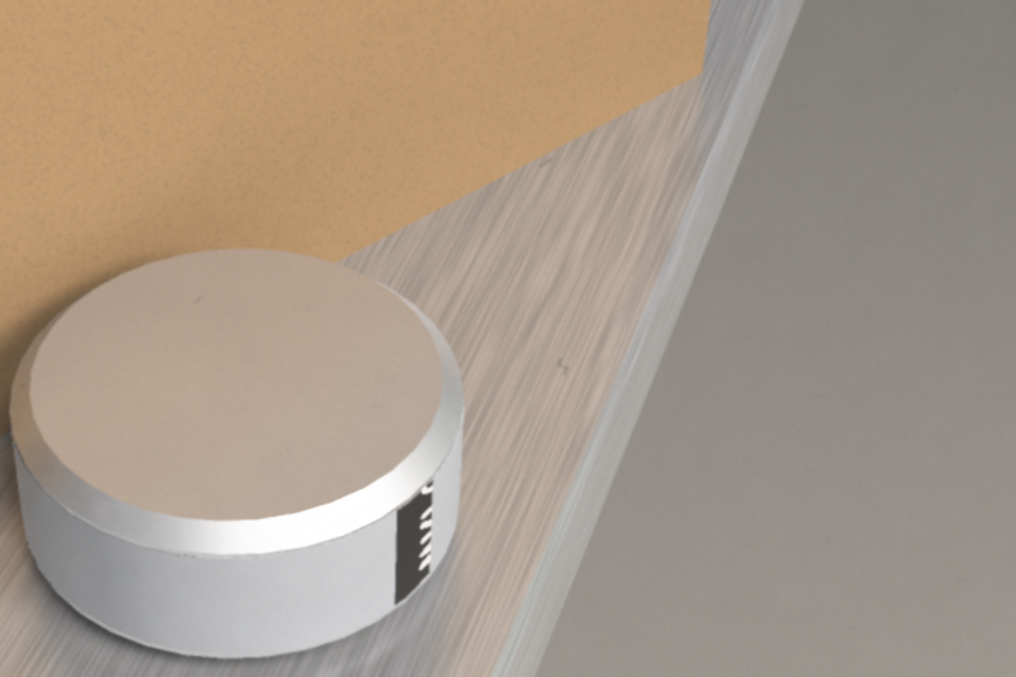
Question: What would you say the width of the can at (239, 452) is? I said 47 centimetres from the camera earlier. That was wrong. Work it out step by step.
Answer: Distance from the camera ~ 41.2 cm
Edges: (14, 453), (460, 453)
Size in the image = 460 - 14 = 446 px
Focal length ~ 2250 px
Actual size = distance from the camera * size in the image / focal length = 41.2 * 446 / 2250 = 8.2 cm
